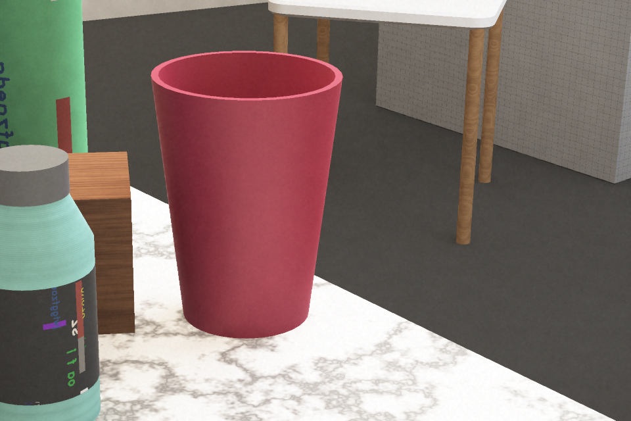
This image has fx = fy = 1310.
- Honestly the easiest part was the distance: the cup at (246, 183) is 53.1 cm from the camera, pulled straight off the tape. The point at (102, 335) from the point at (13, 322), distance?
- 10.2 cm
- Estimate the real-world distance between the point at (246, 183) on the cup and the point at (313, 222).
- 4.1 cm
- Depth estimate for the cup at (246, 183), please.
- 53.1 cm
